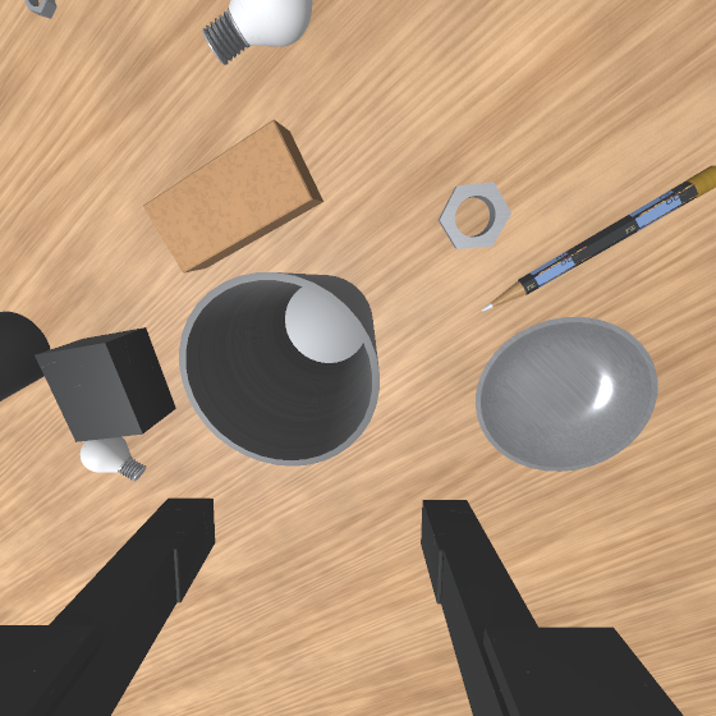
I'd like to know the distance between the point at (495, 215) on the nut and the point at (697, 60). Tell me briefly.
approx 4.5 inches

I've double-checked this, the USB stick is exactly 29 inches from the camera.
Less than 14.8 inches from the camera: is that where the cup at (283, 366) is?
yes

